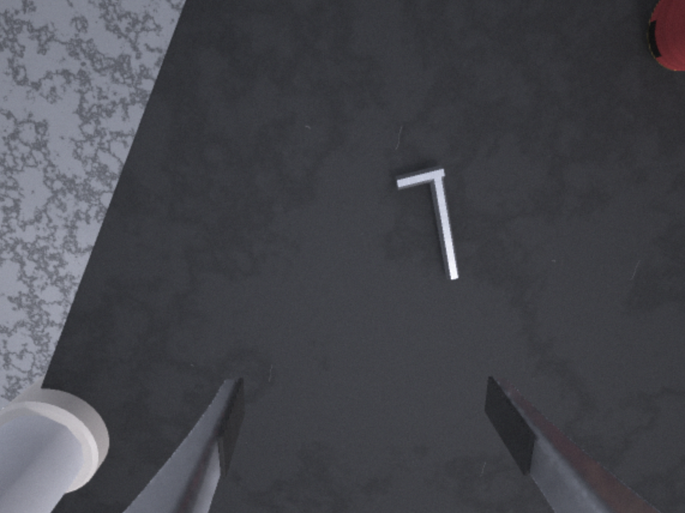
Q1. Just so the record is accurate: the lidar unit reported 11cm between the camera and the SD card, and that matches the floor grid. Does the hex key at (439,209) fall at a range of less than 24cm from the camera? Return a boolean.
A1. False

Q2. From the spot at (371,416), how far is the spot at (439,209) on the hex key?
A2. 18cm

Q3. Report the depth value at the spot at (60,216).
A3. 112.8cm

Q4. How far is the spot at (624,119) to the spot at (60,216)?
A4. 130.3cm

